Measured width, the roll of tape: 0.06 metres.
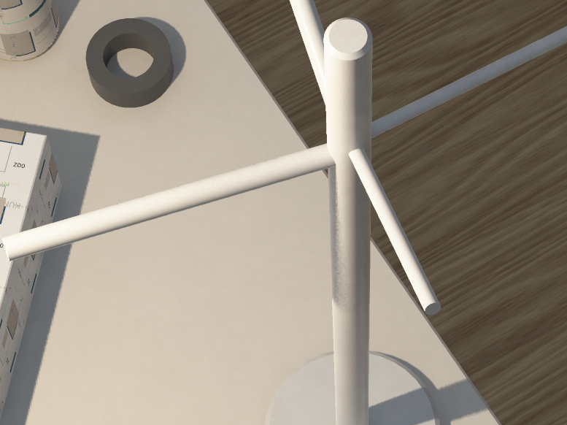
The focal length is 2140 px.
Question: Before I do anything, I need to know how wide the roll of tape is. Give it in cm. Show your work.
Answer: Real span ≈ 6.0 cm, as given
So the width is 6.0 cm.
